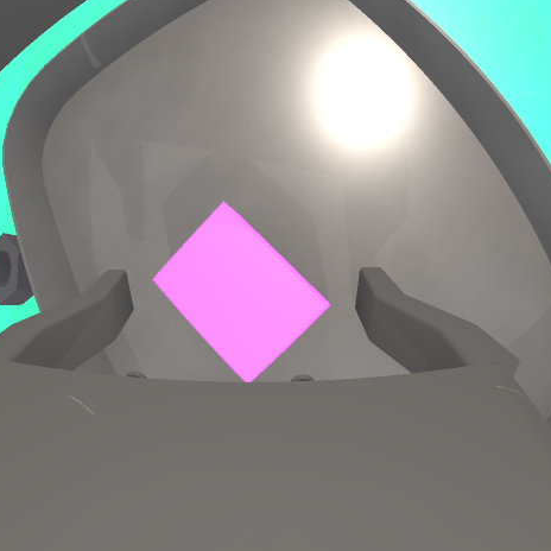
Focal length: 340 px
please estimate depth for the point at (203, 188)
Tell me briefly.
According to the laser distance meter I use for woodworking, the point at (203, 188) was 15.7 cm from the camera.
From what you told me, 15.7 cm.
